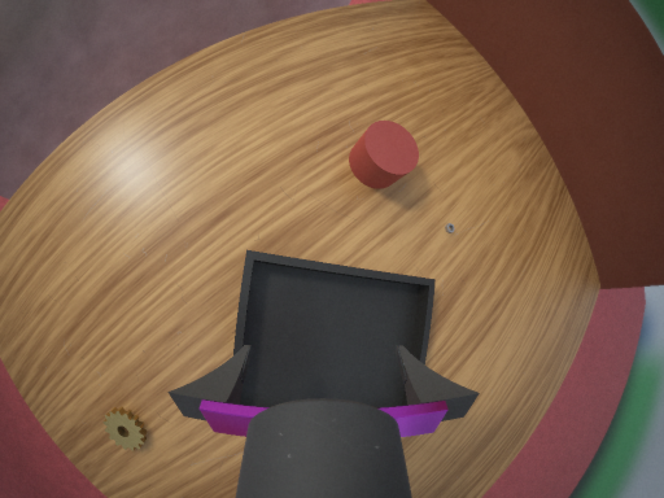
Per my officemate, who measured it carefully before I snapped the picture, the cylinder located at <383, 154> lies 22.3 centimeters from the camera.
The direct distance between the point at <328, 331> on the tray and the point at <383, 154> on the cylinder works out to 15.9 centimeters.
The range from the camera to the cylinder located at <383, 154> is 22.3 centimeters.
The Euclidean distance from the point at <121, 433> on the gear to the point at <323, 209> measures 28.8 centimeters.
